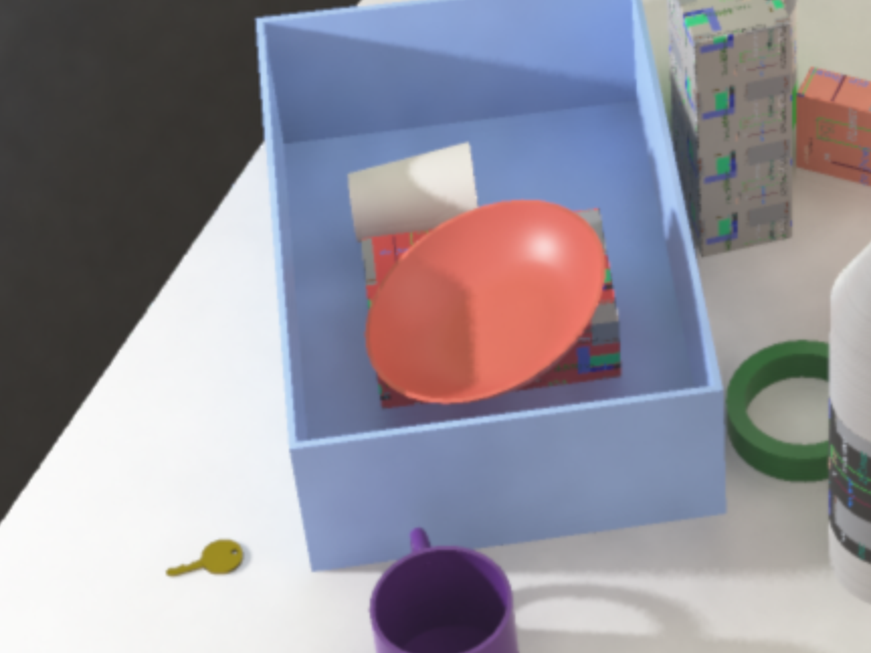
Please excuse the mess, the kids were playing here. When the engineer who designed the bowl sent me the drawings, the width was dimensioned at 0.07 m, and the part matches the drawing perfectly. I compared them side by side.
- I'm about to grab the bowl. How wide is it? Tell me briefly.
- In reality, the bowl is 0.07 m wide.
